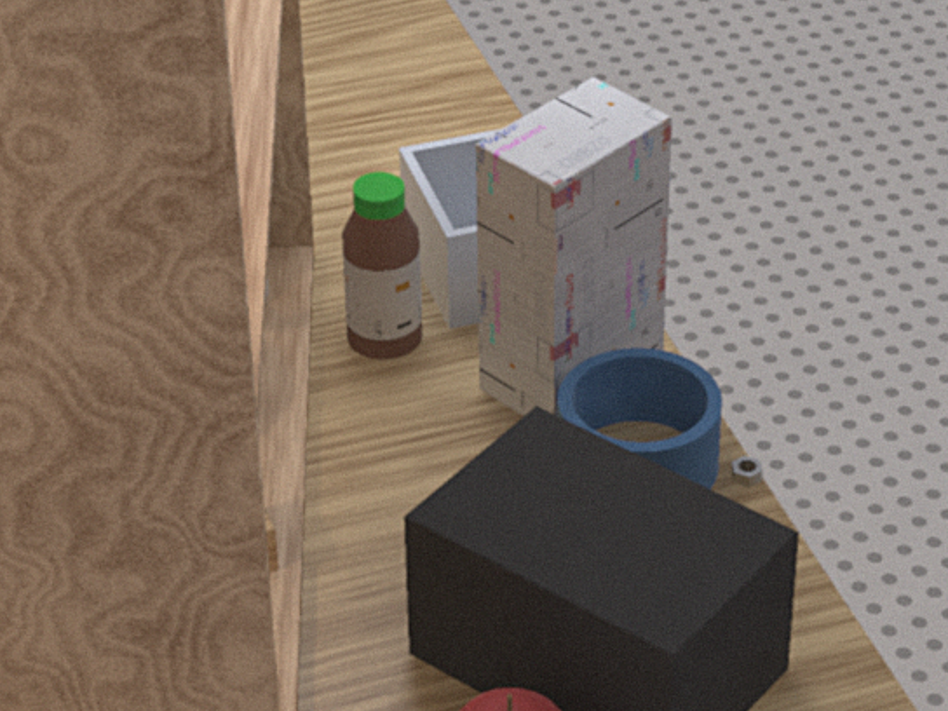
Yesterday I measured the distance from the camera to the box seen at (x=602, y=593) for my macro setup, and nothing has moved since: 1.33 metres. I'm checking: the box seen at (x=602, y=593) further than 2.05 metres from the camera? No.
